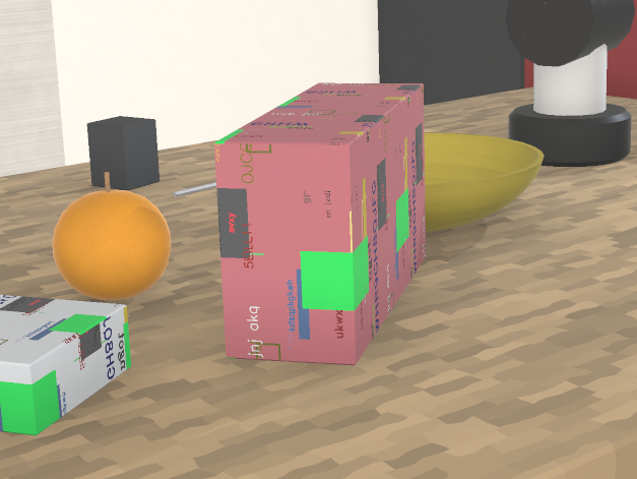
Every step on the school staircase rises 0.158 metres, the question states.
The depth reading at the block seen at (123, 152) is 0.911 metres.
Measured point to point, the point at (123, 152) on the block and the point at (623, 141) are 0.361 metres apart.
